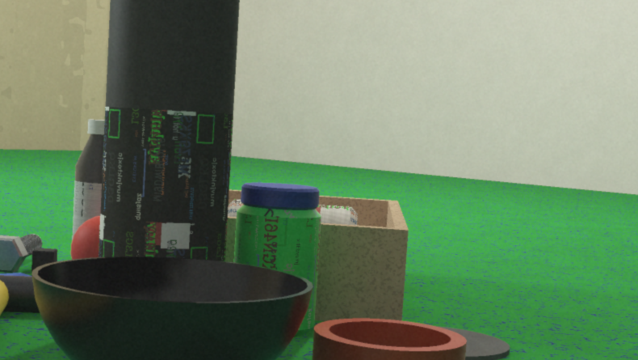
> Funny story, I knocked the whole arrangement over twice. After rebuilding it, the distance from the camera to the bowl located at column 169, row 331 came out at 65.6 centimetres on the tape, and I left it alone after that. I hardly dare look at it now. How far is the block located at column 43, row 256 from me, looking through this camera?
around 121.1 centimetres
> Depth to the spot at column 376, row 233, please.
around 103 centimetres
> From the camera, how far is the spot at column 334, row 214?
around 118.9 centimetres
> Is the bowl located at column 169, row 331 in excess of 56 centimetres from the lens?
yes
